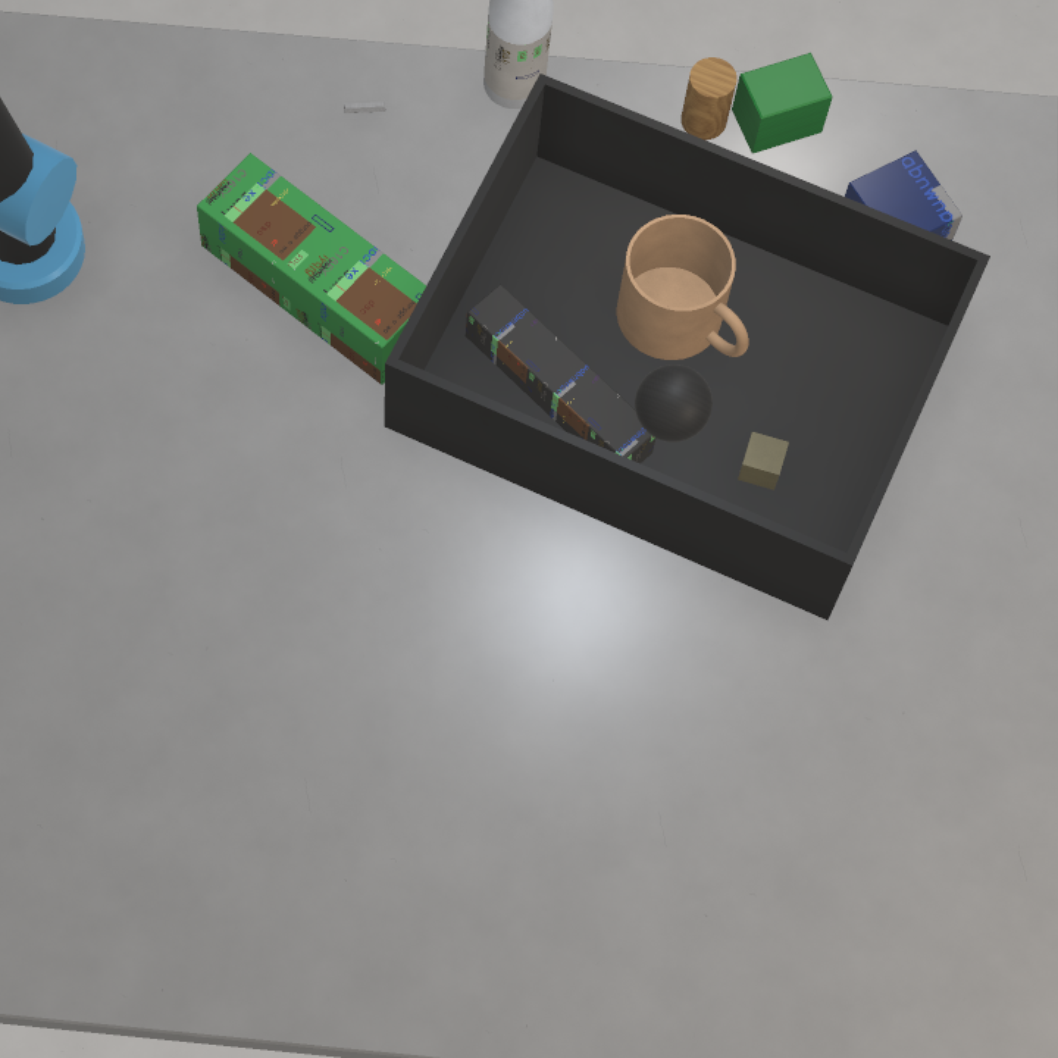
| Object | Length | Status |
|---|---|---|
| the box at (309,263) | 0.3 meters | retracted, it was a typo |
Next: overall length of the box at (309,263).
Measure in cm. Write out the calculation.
Depth ≈ 217.9 cm
Edge pixels: (214, 189), (400, 332)
Size in pixels = √((400 - 214)² + (332 - 189)²) = 235 px
Focal length ≈ 2620 px
True size = depth · size in pixels / focal length = 217.9 · 235 / 2620 = 19.5 cm
